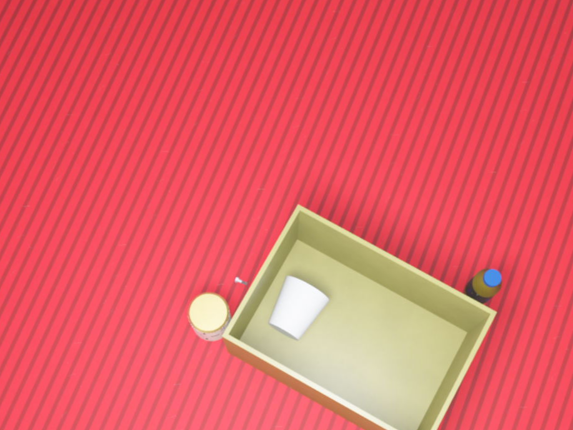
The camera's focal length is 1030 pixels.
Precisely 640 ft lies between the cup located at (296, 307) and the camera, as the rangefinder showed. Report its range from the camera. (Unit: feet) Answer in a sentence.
It looks closer to 6.1 ft, so I'd double-check that 640 ft.
